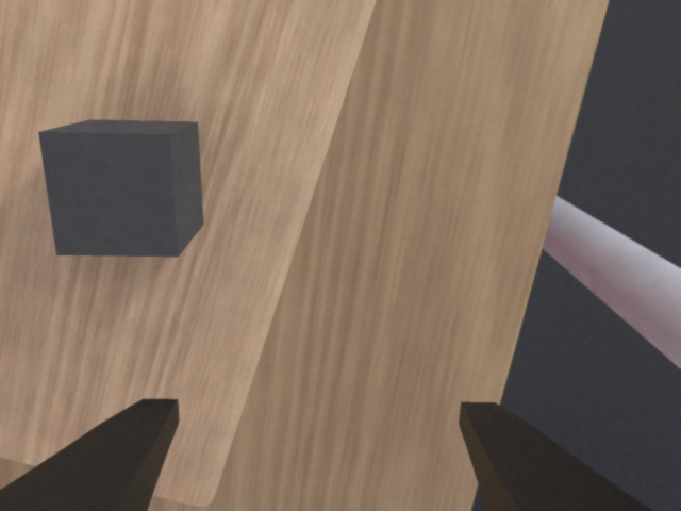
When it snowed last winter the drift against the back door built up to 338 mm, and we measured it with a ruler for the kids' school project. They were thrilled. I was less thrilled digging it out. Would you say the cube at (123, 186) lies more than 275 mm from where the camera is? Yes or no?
No.

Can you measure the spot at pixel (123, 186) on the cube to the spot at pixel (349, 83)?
110 mm.

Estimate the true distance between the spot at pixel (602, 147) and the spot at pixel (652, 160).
117 mm.

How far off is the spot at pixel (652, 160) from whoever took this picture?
1228 mm.

